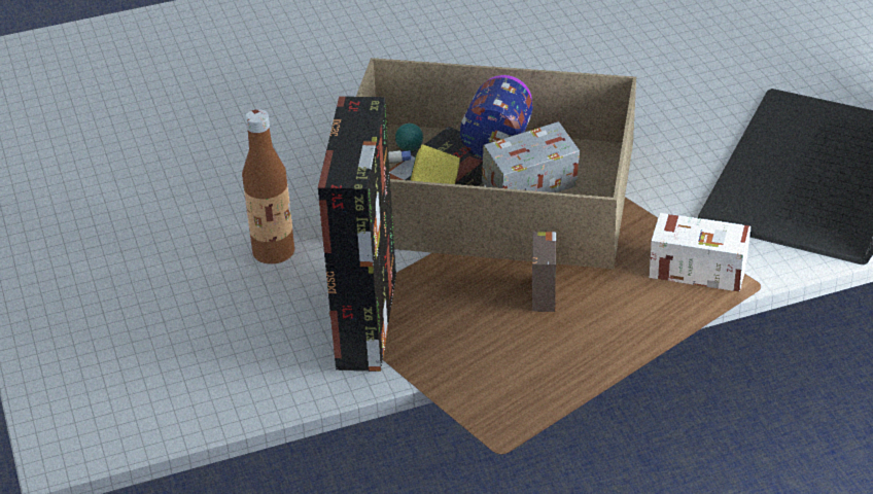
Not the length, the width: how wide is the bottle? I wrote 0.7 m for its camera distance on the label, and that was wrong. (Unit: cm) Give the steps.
Depth ~ 225.2 cm
Endpoints: (244, 189), (286, 184)
Size in pixels = sqrt((286 - 244)**2 + (189 - 184)**2) = 42 px
Focal length ~ 1660 px
Physical size = depth * size in pixels / focal length = 225.2 * 42 / 1660 = 5.7 cm
